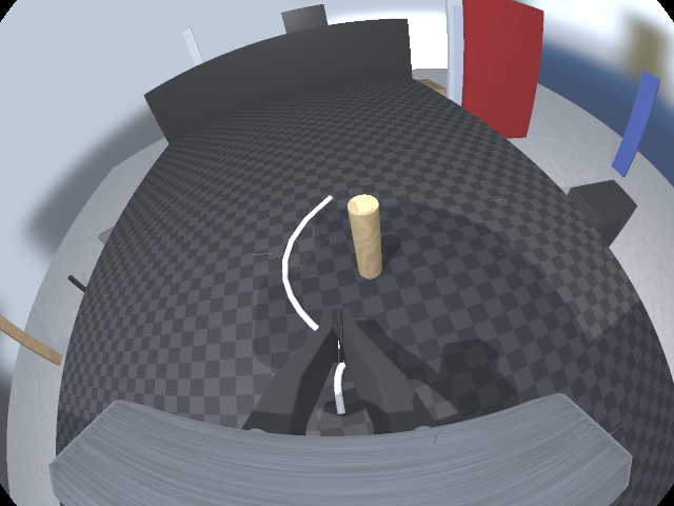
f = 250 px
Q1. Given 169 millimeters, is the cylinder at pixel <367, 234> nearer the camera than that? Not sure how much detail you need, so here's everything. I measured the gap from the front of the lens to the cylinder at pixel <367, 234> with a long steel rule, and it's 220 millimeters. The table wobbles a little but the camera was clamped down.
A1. no

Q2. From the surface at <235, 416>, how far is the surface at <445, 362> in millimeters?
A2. 210 millimeters

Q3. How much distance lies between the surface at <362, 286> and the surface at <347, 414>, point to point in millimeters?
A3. 135 millimeters

